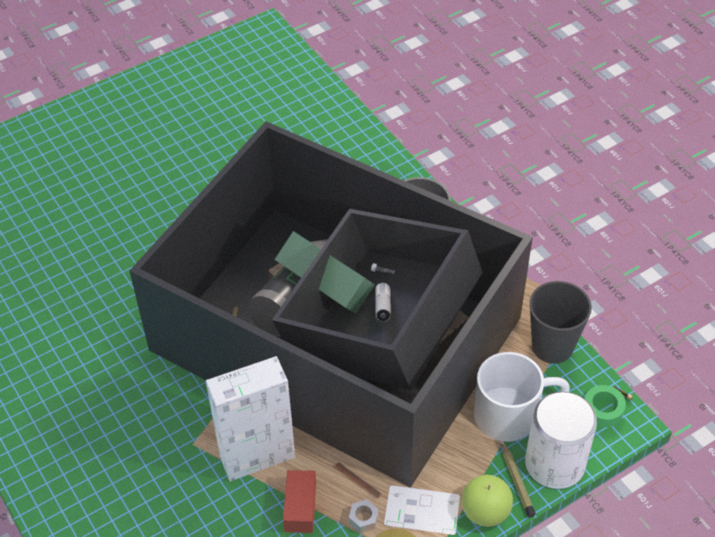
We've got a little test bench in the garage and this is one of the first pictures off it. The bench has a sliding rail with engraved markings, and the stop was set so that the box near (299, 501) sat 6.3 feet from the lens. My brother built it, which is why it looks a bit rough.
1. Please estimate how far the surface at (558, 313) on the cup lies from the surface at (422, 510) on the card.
1.4 feet
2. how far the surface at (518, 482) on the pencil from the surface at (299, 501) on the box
1.1 feet
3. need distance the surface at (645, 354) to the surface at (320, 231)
4.9 feet
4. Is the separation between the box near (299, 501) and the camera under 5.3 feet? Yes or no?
no
